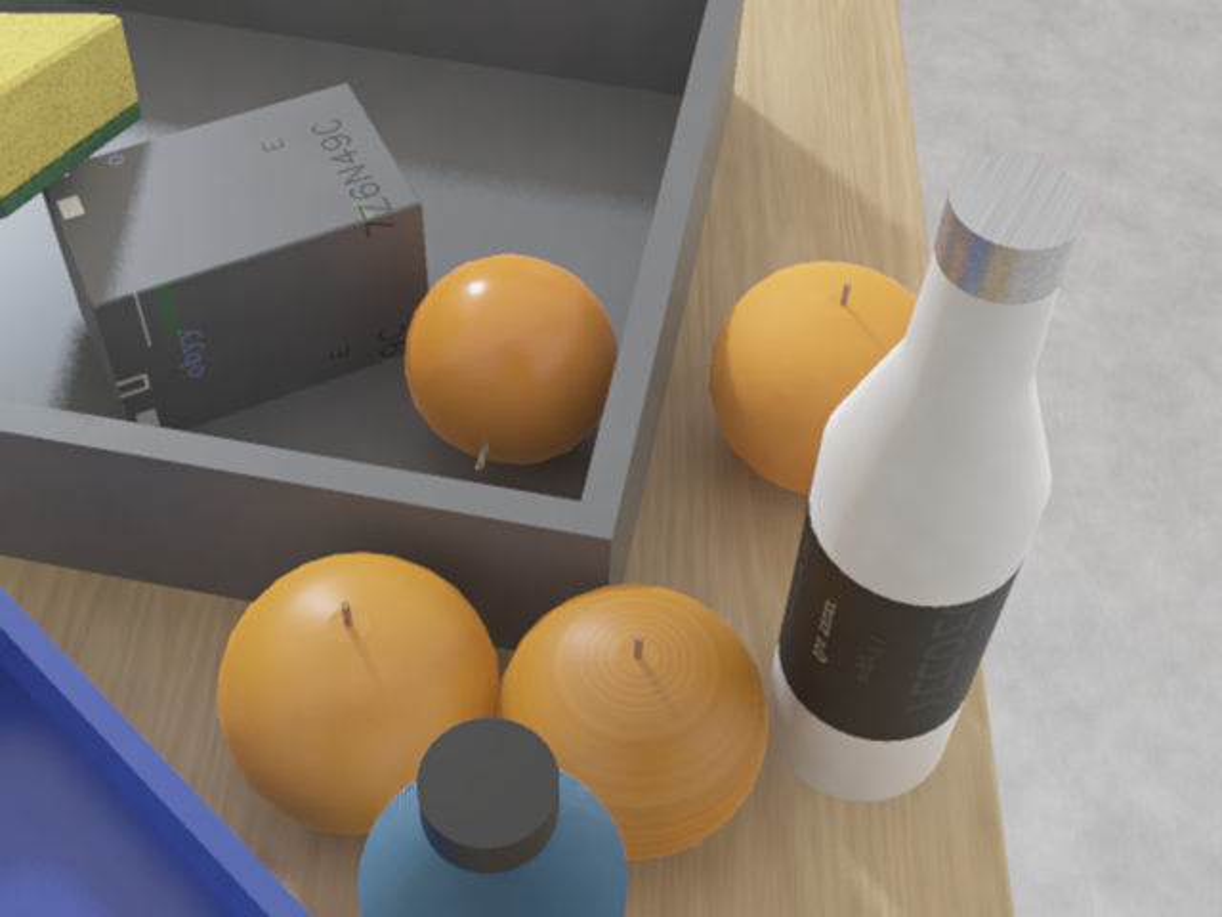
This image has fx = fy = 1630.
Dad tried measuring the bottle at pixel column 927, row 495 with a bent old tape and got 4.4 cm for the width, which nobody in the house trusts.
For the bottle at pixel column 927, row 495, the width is 5.8 cm.
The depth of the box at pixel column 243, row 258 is 54.6 cm.
